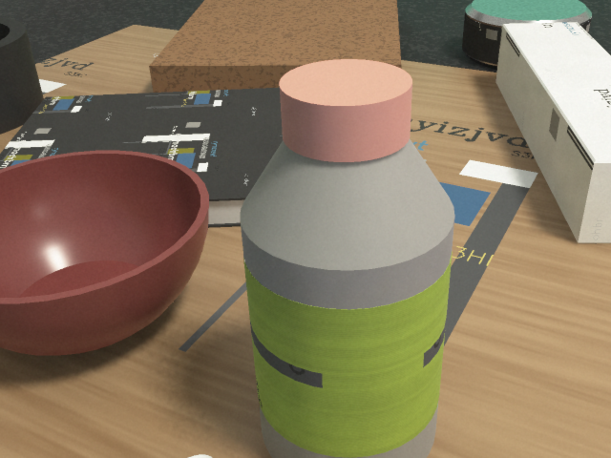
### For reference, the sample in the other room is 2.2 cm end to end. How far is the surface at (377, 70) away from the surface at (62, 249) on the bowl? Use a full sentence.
As the crow flies, the surface at (62, 249) on the bowl to the surface at (377, 70) is 17.5 cm.

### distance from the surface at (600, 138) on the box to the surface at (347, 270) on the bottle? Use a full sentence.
The segment joining the surface at (600, 138) on the box and the surface at (347, 270) on the bottle has a length of 18.3 cm.

